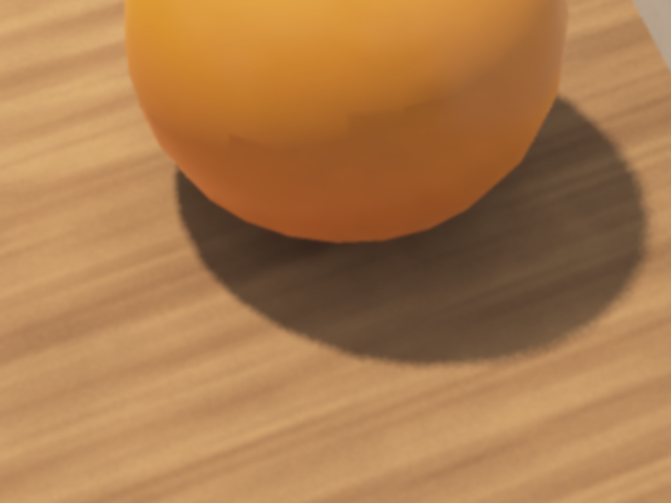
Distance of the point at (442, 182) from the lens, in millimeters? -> 436
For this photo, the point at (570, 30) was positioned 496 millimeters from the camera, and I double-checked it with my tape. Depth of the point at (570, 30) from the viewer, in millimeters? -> 496
